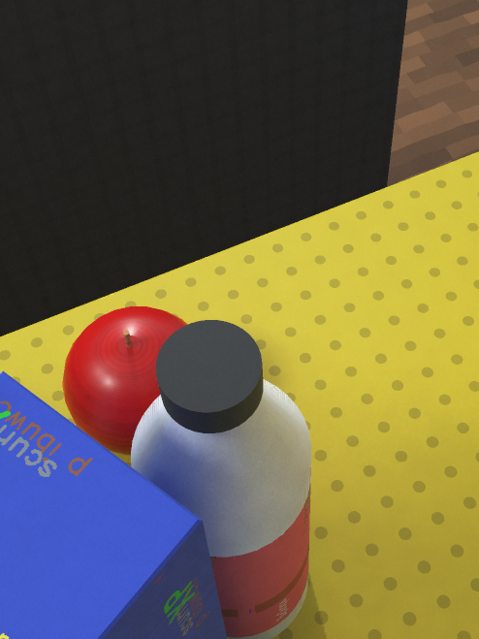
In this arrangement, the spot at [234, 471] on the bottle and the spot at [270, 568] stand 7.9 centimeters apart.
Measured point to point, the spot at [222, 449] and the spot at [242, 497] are 2.5 centimeters apart.
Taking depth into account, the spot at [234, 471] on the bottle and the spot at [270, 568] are 7.9 centimeters apart.
